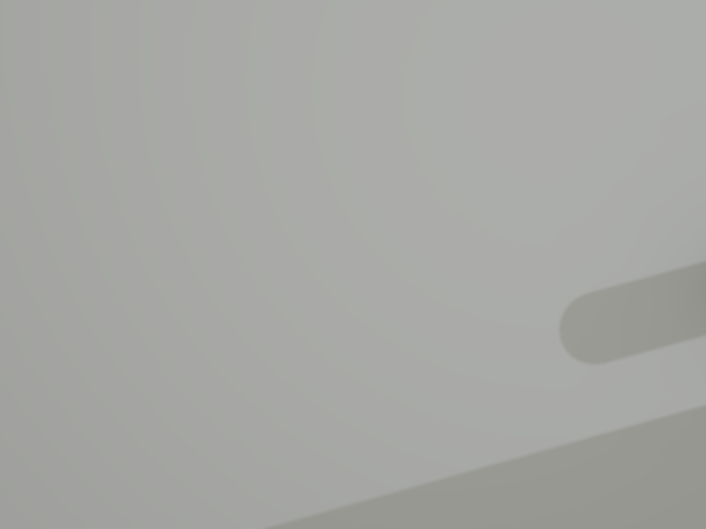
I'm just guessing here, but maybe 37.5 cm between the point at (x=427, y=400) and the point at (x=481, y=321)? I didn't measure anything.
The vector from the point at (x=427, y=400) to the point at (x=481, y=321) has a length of 2.2 cm.
